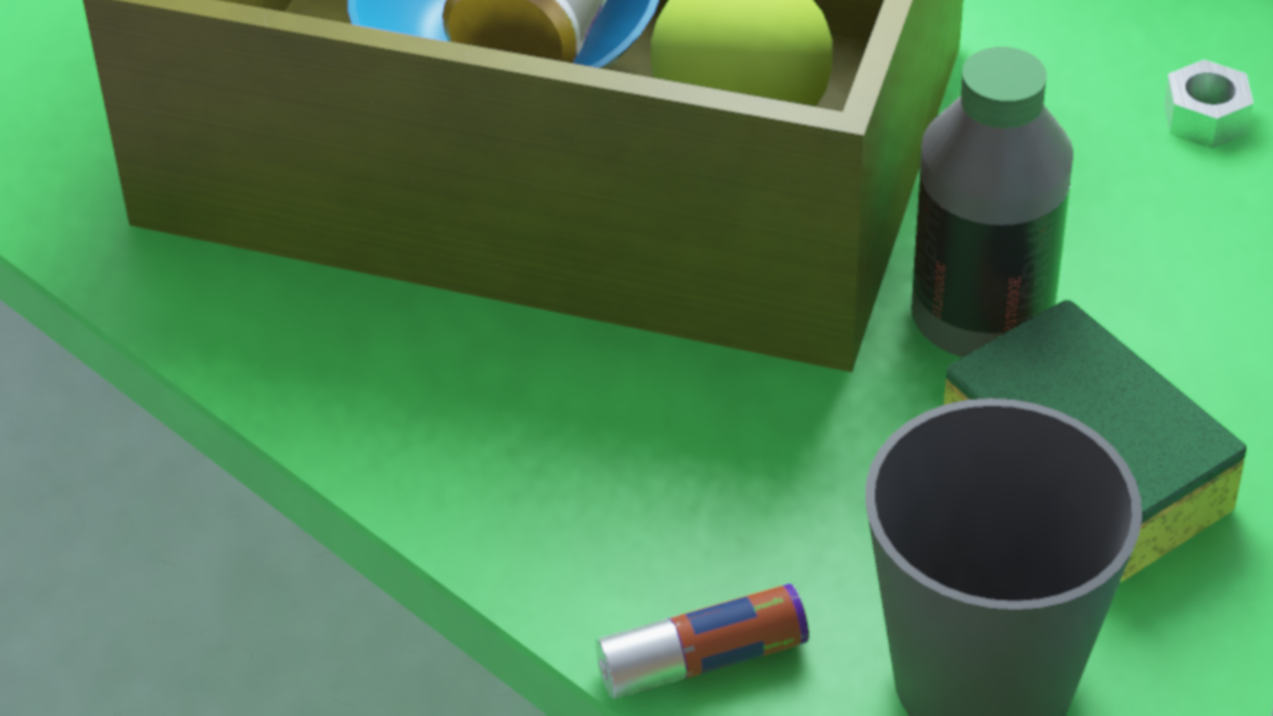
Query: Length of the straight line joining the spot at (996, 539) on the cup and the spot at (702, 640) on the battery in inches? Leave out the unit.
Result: 4.1
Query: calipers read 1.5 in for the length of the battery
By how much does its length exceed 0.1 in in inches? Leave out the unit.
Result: 1.4
